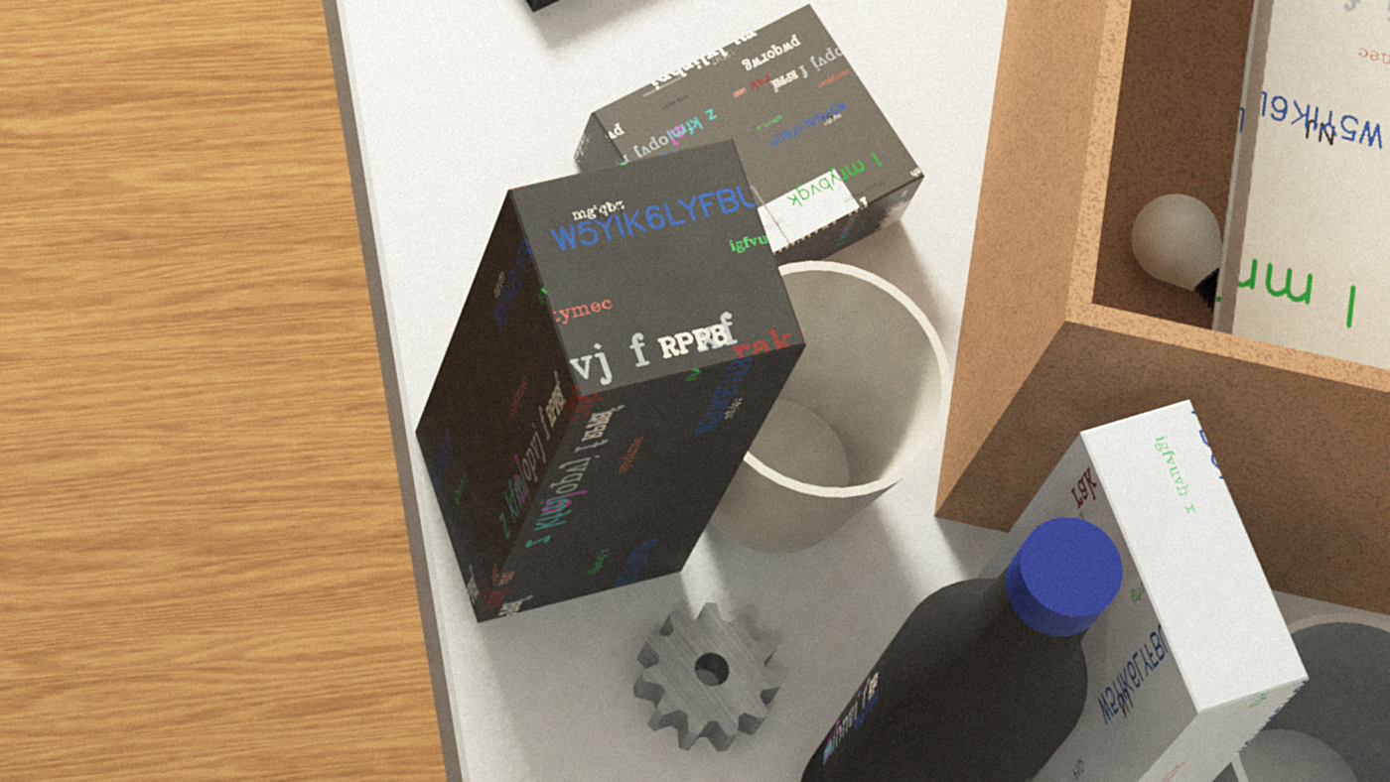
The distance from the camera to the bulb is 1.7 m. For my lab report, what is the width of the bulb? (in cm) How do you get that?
Depth = 170.0 cm (your figure)
Endpoints: (1138, 215), (1220, 265)
Size in pixels = √((1220 - 1138)² + (265 - 215)²) = 96 px
Focal length ≈ 5010 px
True size = depth × size in pixels / focal length = 170.0 × 96 / 5010 = 3.3 cm
